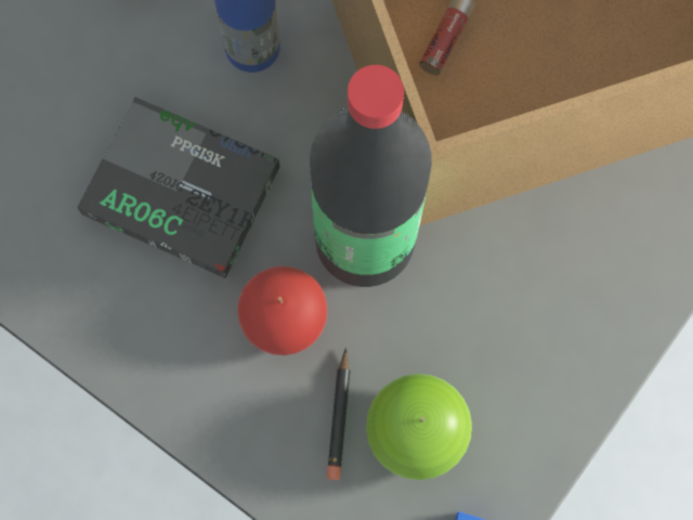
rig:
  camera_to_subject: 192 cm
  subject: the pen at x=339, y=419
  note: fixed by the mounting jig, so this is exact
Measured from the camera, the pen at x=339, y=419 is 192 cm away.
